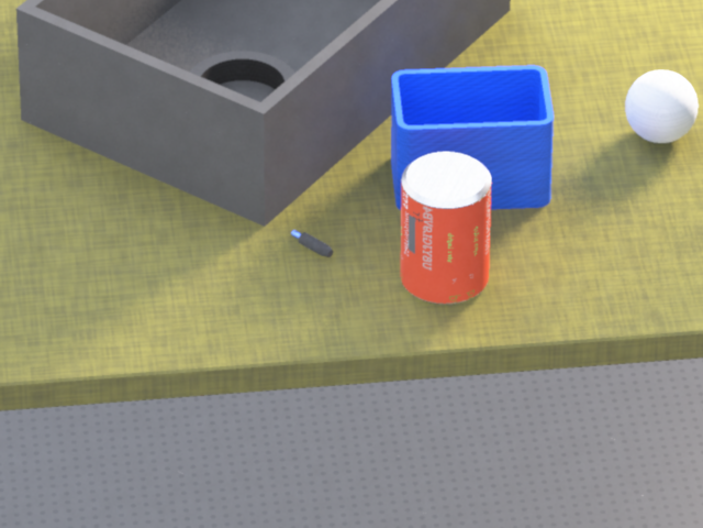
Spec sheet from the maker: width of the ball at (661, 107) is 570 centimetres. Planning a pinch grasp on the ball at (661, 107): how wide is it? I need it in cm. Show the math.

570 centimetres can't be right, so I'll go by the picture.
Distance ≈ 436.0 cm
Opposite edges: (625, 106), (696, 106)
Apparent span = 696 - 625 = 71 px
Focal length ≈ 5040 px
True span = distance * apparent span / focal length = 436.0 * 71 / 5040 = 6.1 cm
